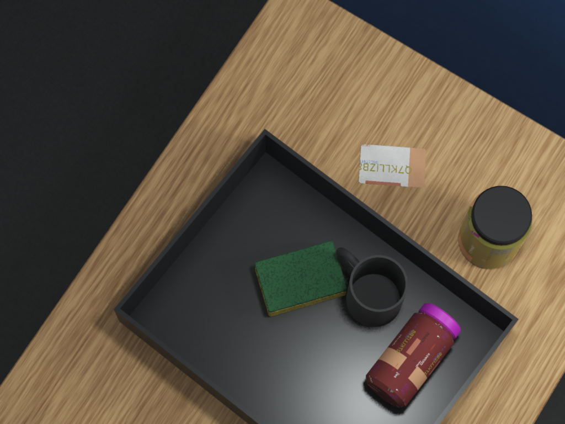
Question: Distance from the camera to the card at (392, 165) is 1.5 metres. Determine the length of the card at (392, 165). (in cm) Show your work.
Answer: Depth = 150.0 cm (given)
Edge pixels: (359, 163), (424, 168)
Size in the image = √((424 - 359)² + (168 - 163)²) = 65 px
Focal length ≈ 1530 px
Actual size = depth × size in the image / focal length = 150.0 × 65 / 1530 = 6.4 cm
